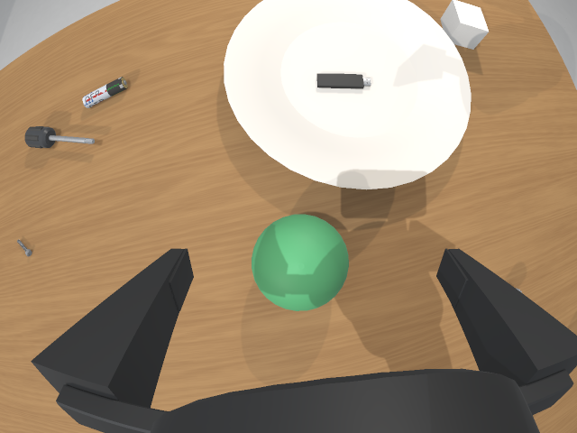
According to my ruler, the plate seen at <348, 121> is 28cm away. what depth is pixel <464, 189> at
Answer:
27.6cm
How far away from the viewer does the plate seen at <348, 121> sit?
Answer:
28cm
